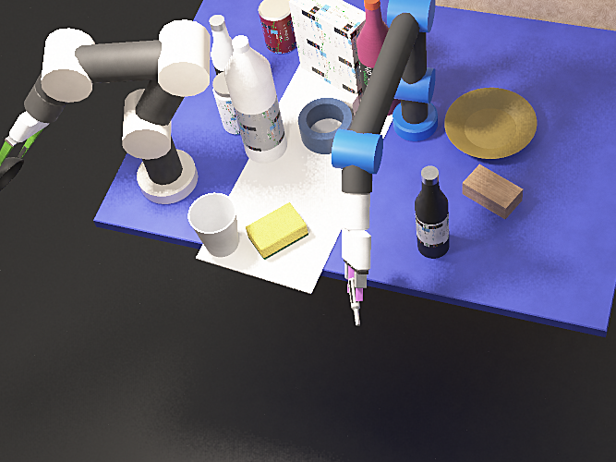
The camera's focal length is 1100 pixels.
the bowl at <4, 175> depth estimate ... 7ft
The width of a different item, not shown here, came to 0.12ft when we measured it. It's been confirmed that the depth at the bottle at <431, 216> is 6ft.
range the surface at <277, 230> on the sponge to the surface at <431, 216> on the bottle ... 1ft
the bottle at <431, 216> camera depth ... 6ft
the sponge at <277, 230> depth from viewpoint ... 6ft
